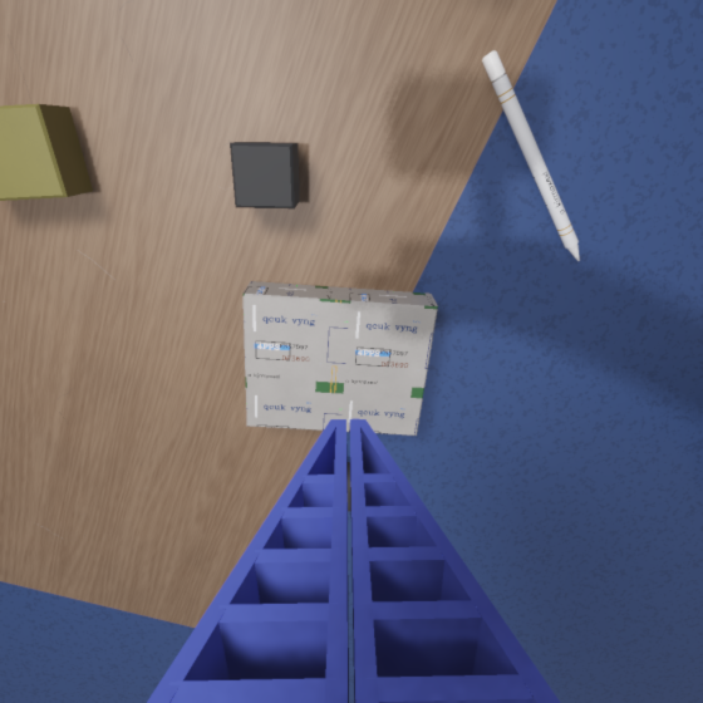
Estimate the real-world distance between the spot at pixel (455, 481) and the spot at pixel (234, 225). about 23.4 cm
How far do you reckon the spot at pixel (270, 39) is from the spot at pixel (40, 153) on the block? about 12 cm
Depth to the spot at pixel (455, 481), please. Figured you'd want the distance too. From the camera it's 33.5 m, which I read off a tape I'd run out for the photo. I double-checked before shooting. About 33.5 cm, going by the photo. Is 33.5 m a typo?
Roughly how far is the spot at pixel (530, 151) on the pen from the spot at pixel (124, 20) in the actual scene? about 20.5 cm
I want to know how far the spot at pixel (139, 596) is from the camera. about 38.6 cm
